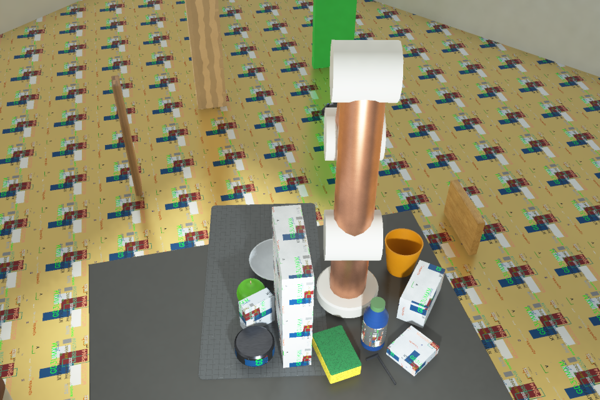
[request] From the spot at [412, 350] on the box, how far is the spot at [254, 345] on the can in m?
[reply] Around 0.33 m, point to point.
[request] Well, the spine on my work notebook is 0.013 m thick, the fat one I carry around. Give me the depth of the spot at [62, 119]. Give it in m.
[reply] Depth: 3.61 m.
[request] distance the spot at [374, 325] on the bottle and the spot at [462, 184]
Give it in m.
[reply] I'd say 2.04 m.
